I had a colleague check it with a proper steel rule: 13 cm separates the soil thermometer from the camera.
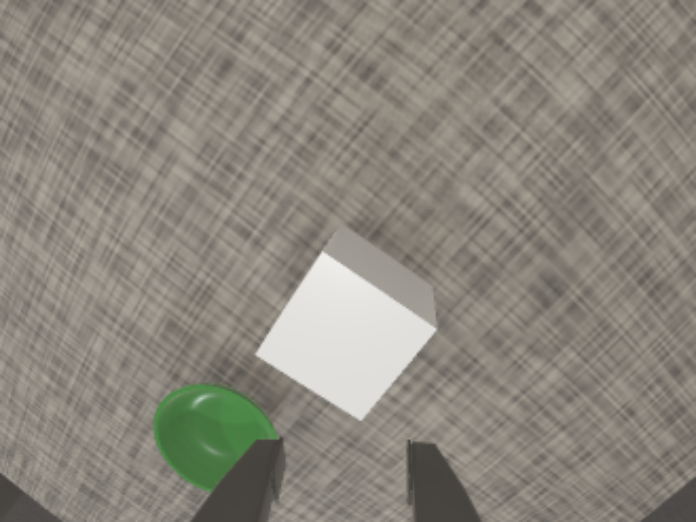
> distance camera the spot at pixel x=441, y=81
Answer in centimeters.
23.2 cm
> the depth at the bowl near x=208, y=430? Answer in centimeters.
29.7 cm
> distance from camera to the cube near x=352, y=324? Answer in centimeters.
21 cm
